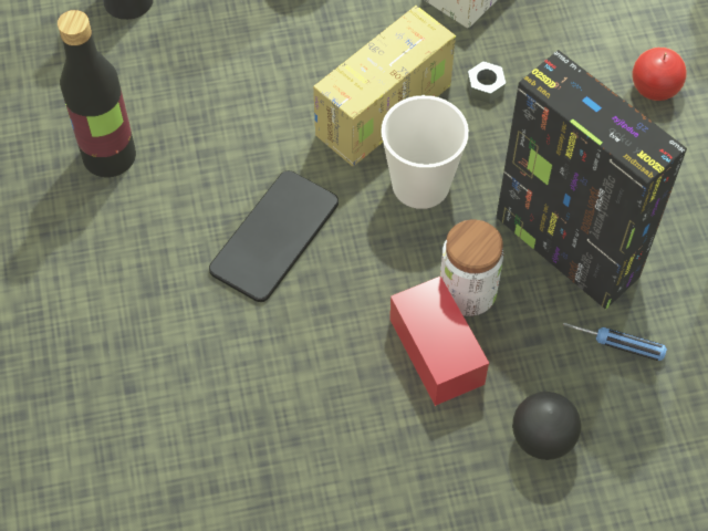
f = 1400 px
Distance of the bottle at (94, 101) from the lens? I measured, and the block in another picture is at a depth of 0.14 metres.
It's 1.43 metres away.
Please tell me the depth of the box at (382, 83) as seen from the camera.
It's roughly 1.5 metres from the lens.
